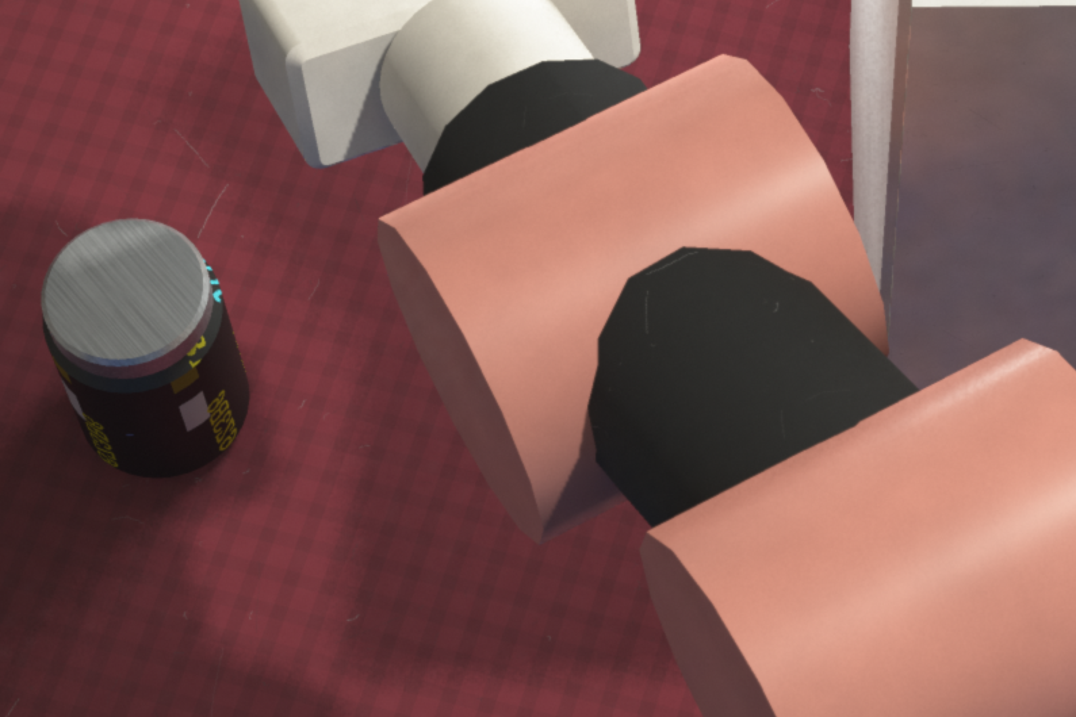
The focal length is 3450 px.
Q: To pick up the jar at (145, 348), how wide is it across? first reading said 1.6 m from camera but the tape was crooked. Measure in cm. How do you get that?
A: Distance ~ 136.0 cm
Opposite edges: (62, 382), (227, 314)
Size in pixels = sqrt((227 - 62)**2 + (382 - 314)**2) = 178 px
True size = distance * size in pixels / focal length = 136.0 * 178 / 3450 = 7.0 cm
